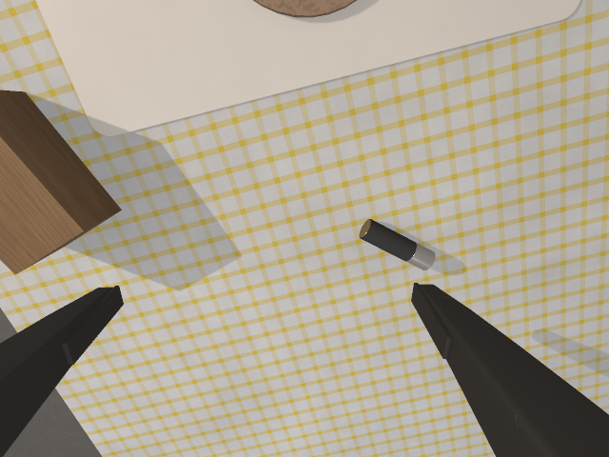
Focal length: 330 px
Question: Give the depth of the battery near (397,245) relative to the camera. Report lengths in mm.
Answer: 206

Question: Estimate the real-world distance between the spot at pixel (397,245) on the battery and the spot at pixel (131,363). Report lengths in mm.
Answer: 217

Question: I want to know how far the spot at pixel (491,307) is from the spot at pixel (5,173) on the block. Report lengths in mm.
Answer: 308

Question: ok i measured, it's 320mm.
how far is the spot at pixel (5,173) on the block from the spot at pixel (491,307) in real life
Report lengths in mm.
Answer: 320

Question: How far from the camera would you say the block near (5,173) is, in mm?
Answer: 168

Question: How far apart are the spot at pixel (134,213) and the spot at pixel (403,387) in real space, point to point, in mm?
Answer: 250

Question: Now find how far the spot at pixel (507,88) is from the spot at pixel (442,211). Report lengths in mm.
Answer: 83

